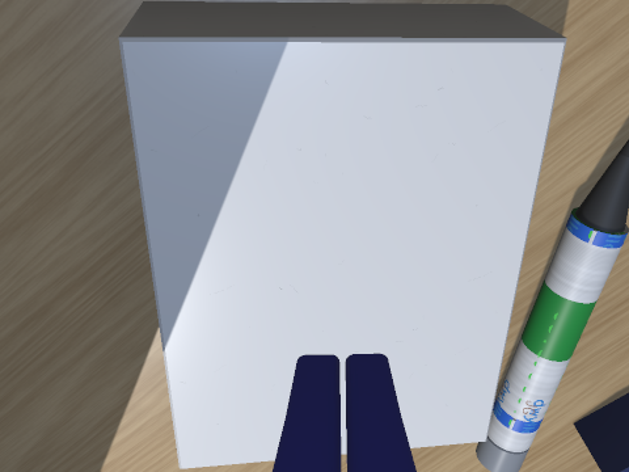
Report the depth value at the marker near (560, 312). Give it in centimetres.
21.4 cm
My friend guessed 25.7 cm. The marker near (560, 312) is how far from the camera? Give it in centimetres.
21.4 cm
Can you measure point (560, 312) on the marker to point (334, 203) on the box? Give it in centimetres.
10.2 cm
